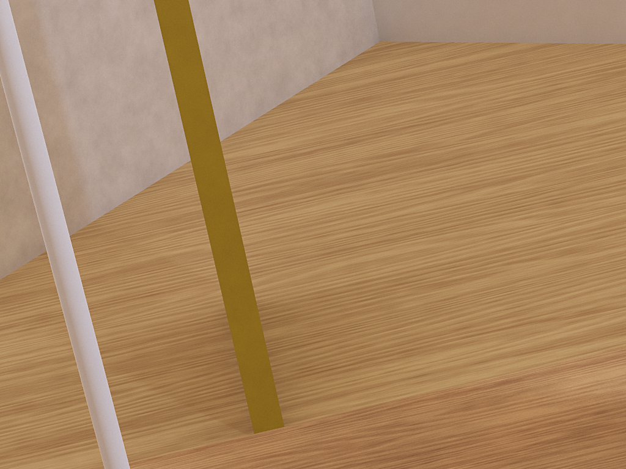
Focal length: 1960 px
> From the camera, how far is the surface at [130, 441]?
Somewhere near 305.1 centimeters.
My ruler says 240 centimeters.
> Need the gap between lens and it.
Using the given value, 240 centimeters.
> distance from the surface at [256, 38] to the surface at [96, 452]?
125.2 centimeters
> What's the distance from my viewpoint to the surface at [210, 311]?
The depth is 272.2 centimeters.
